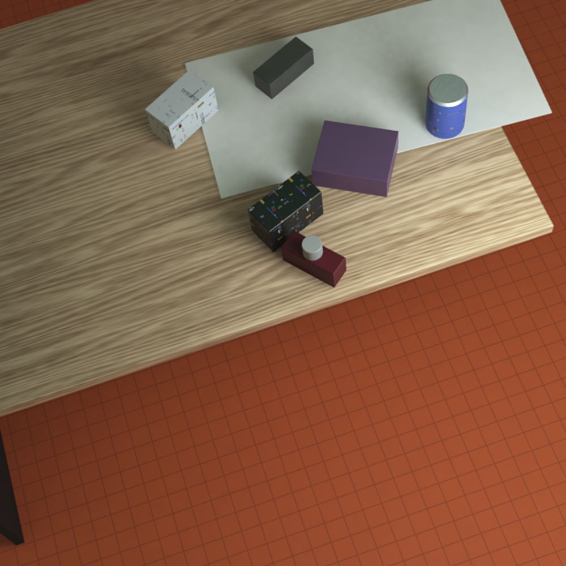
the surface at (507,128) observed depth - 2.84 metres
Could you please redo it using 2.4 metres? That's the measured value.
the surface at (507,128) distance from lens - 2.4 metres
